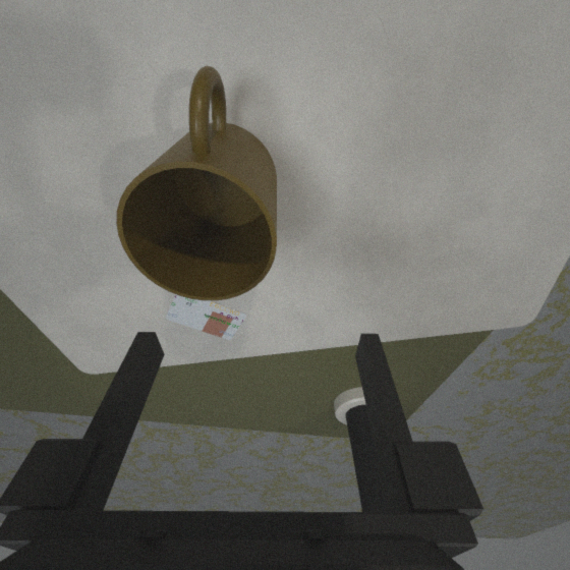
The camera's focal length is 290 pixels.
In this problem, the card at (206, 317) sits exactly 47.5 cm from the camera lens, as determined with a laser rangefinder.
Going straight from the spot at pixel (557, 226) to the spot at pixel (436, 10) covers 31.2 cm.
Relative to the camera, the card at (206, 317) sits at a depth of 47.5 cm.
